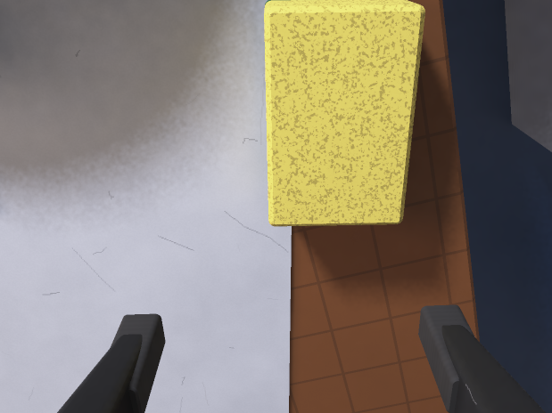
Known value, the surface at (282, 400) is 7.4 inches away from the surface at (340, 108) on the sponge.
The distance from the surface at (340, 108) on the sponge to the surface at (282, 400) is 7.4 inches.
